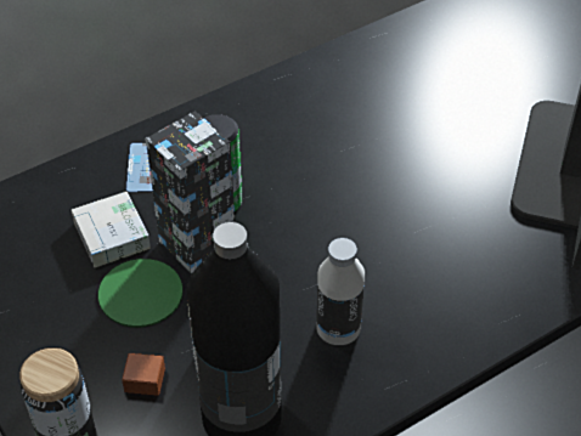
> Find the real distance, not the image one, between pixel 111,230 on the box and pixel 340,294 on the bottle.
32.2 cm
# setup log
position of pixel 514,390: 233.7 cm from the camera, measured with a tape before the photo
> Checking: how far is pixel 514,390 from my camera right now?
233.7 cm
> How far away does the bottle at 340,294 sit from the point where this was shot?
125.6 cm
